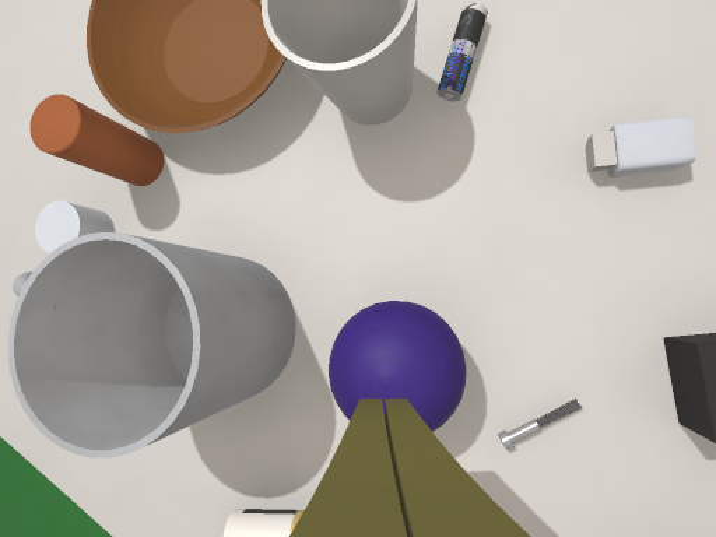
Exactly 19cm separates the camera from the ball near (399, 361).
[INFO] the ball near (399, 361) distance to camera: 19cm.
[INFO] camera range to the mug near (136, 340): 26cm.
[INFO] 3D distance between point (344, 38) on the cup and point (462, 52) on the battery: 7cm.
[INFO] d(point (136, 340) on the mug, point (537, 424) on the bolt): 23cm.
